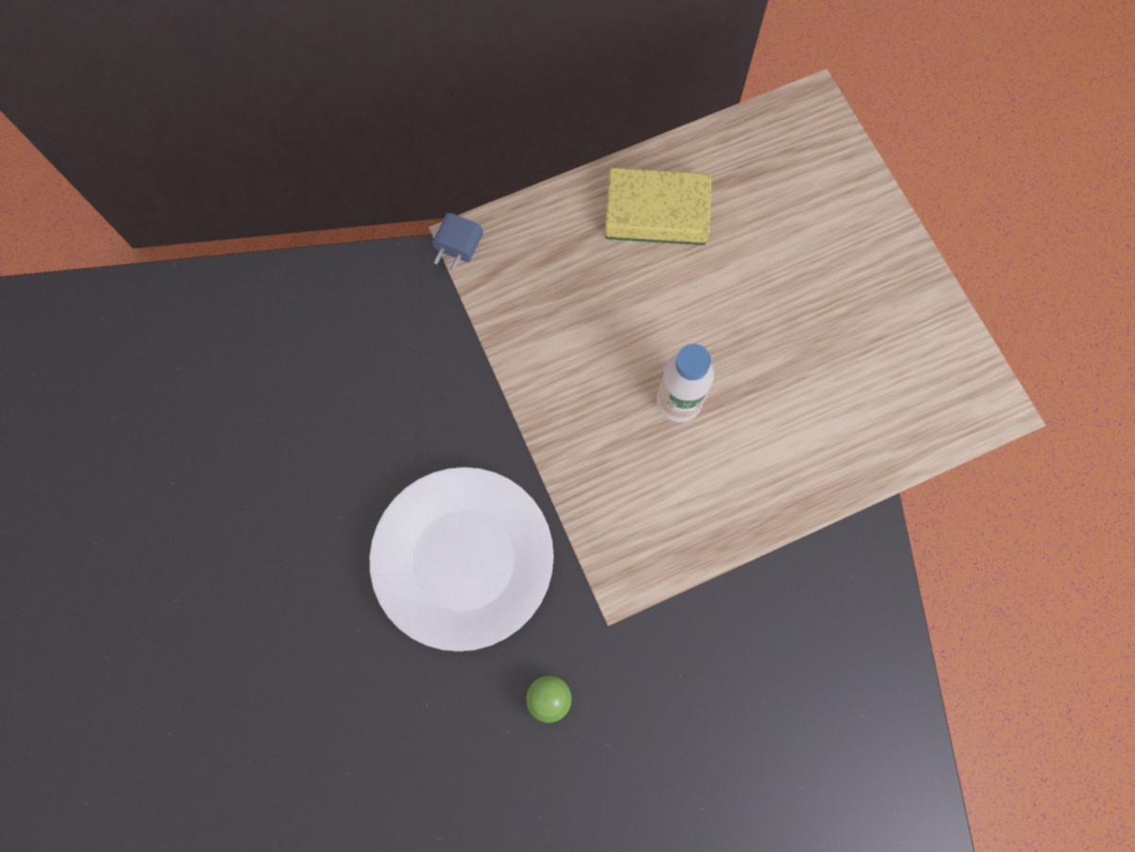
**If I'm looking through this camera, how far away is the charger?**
Around 0.96 meters.

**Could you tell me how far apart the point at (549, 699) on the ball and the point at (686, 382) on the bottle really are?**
Around 0.301 meters.

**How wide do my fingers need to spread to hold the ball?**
Around 0.038 meters.

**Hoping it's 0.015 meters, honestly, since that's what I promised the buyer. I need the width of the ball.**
Around 0.038 meters.

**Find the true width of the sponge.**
Around 0.104 meters.

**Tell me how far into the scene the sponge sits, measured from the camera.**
Around 0.964 meters.

